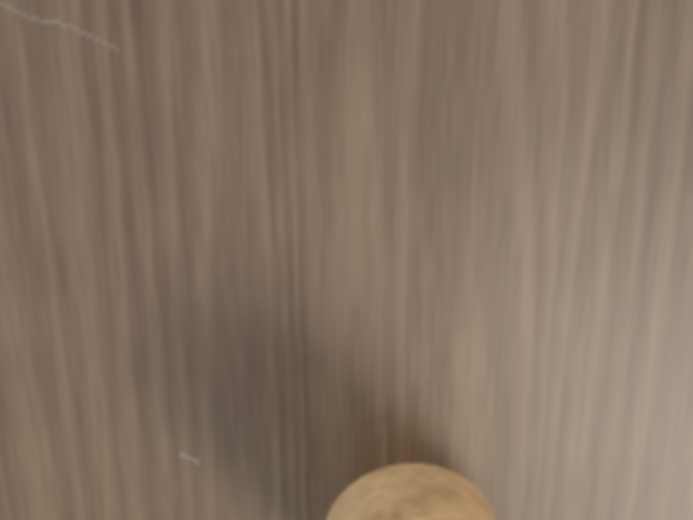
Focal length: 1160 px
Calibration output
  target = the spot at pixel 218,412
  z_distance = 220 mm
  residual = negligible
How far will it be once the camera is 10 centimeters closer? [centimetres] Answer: 12 centimeters
